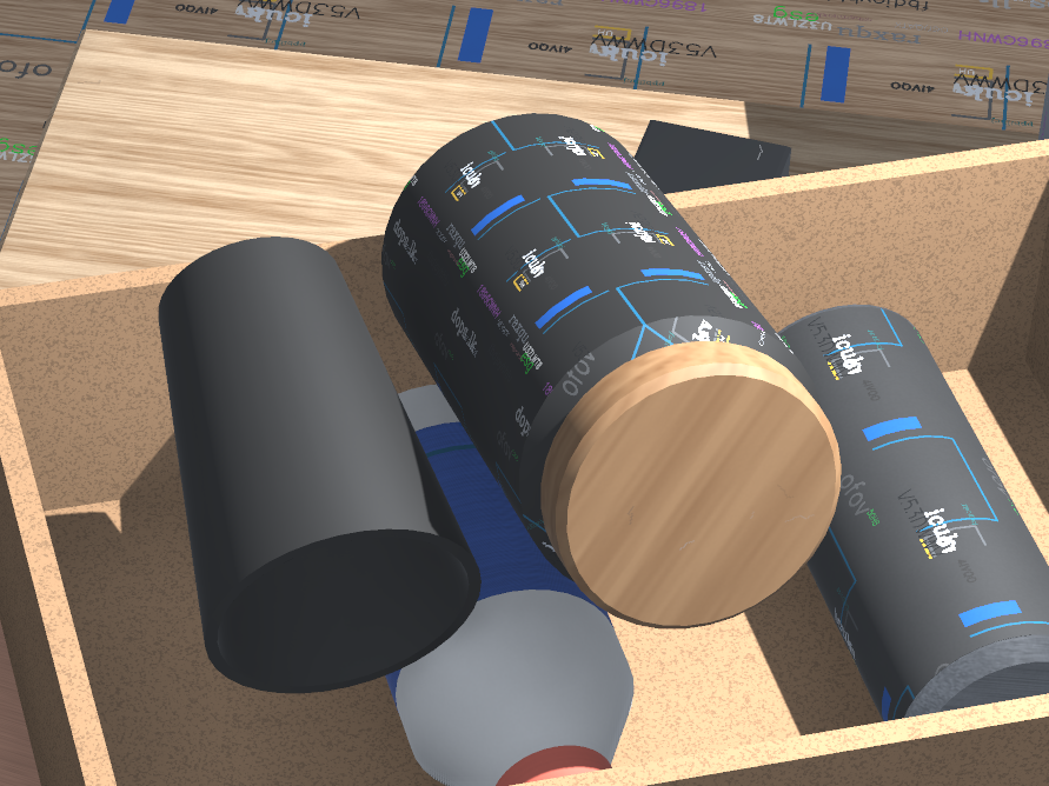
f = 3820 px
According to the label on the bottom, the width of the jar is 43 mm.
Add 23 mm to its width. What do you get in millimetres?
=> 66 mm
